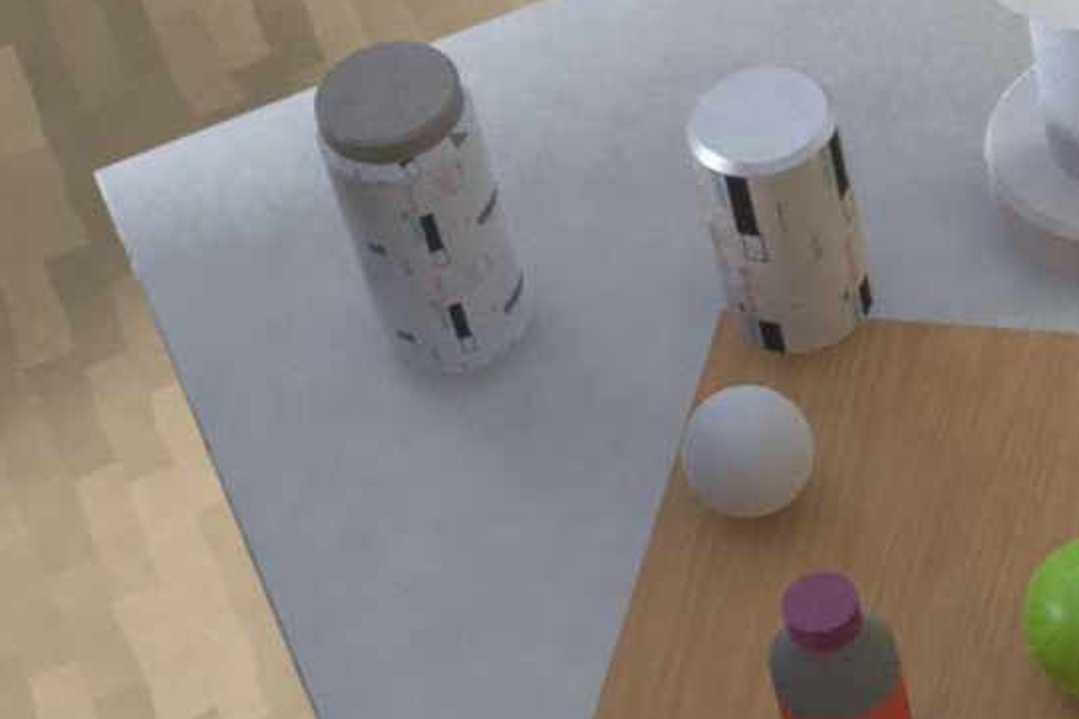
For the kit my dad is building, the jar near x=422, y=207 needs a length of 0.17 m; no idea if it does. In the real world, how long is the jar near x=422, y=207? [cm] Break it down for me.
Depth: about 179.6 cm
Edges: (370, 46), (476, 366)
Apparent size = sqrt((476 - 370)^2 + (366 - 46)^2) = 337 px
Focal length: about 4070 px
Actual size = depth * apparent size / focal length = 179.6 * 337 / 4070 = 14.9 cm
